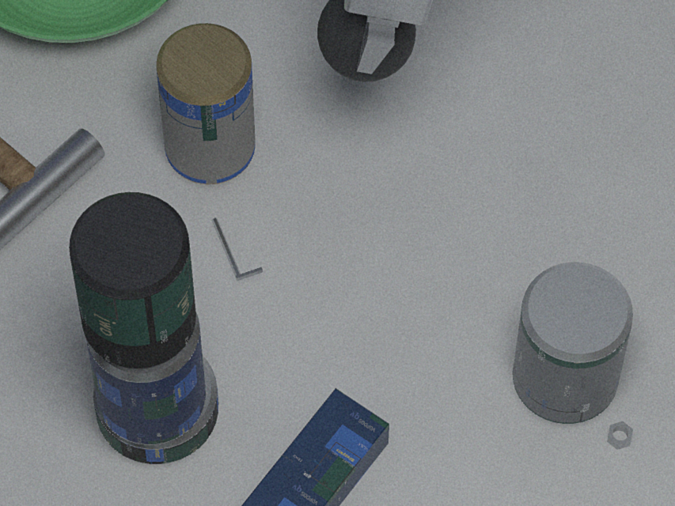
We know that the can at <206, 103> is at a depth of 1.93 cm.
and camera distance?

It looks closer to 1.93 metres, so I'd double-check that 1.93 cm.

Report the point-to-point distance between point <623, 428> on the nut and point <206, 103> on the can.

That's roughly 0.36 metres.

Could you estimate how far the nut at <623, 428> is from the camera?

Around 1.95 metres.

